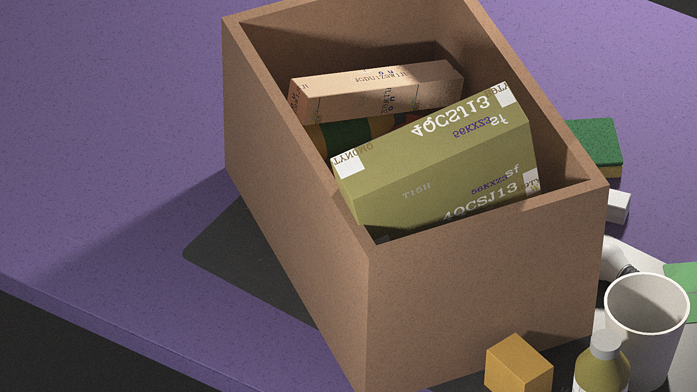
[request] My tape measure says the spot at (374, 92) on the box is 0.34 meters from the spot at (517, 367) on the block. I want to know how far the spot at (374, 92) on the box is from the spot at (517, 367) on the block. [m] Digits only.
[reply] 0.34
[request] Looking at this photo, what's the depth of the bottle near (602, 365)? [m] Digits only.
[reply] 2.61
